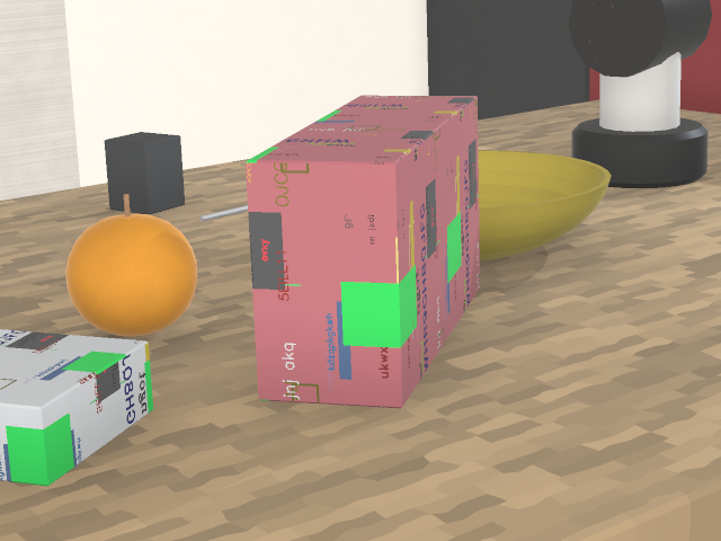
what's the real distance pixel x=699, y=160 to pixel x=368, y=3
around 3597 mm
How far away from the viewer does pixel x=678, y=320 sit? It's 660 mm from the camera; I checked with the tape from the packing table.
660 mm
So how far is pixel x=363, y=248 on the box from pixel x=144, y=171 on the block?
around 391 mm
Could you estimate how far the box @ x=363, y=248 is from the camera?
around 548 mm
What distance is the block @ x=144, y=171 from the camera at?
around 910 mm
